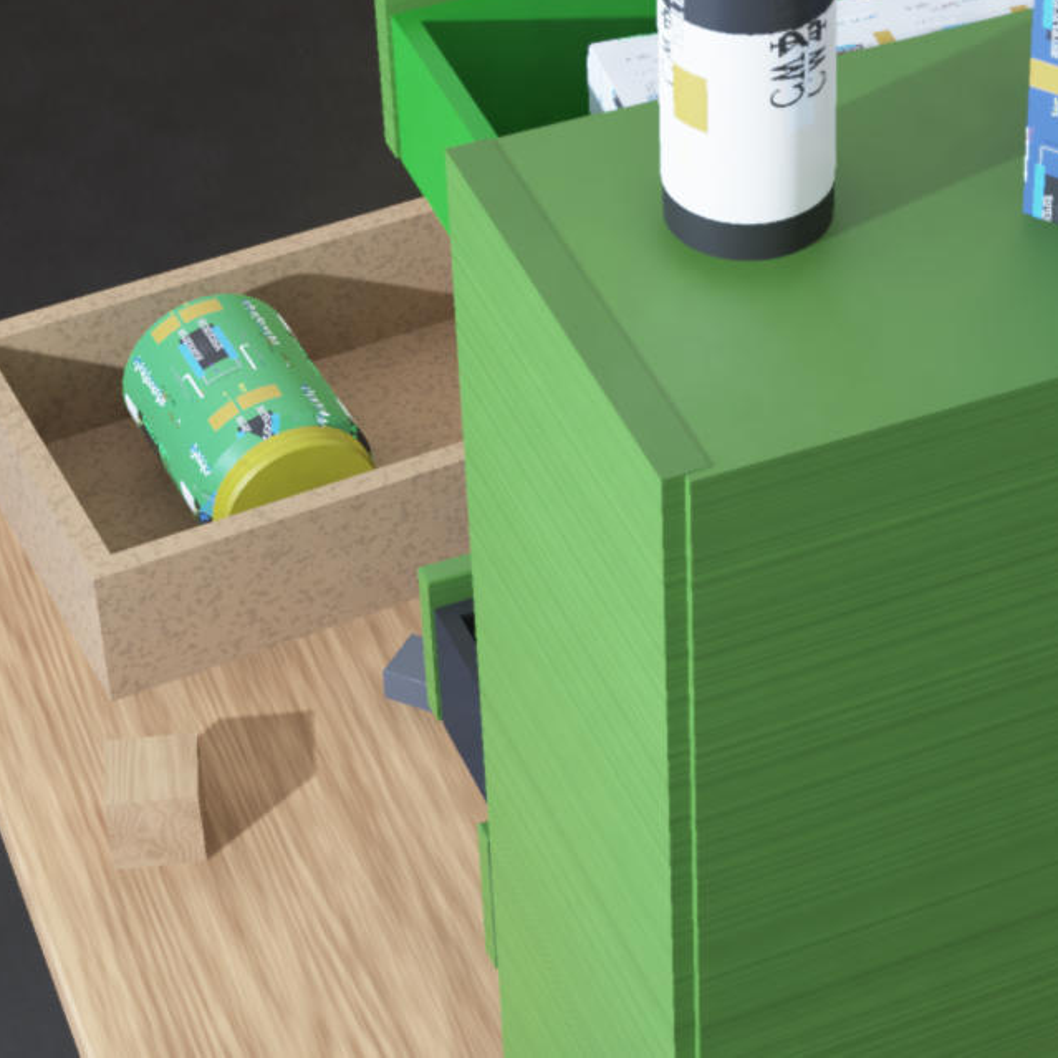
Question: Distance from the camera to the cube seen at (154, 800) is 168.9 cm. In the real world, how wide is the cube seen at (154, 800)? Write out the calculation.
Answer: Depth ≈ 168.9 cm, as given
Edges: (104, 805), (204, 796)
Size in the image = sqrt((204 - 104)^2 + (805 - 796)^2) = 100 px
Focal length ≈ 3860 px
True size = depth * size in the image / focal length = 168.9 * 100 / 3860 = 4.4 cm
